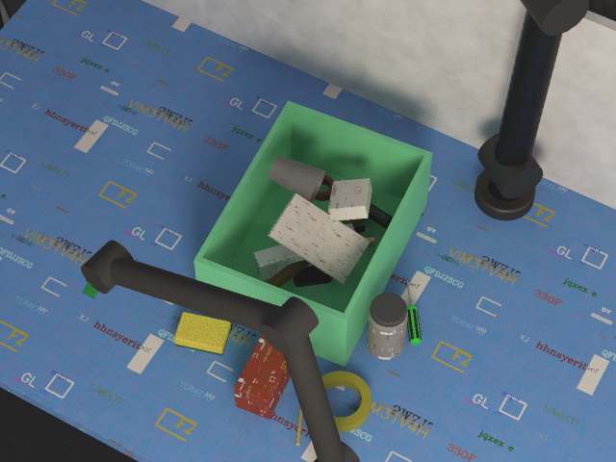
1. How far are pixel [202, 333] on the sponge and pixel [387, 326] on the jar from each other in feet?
Estimated: 1.2 feet.
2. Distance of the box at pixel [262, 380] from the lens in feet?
It's about 8.8 feet away.
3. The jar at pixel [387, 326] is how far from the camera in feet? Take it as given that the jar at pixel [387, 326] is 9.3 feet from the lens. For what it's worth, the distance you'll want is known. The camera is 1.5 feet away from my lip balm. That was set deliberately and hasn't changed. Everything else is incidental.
The camera is 9.3 feet from the jar at pixel [387, 326].
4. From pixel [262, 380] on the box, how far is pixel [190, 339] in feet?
I get 0.6 feet.
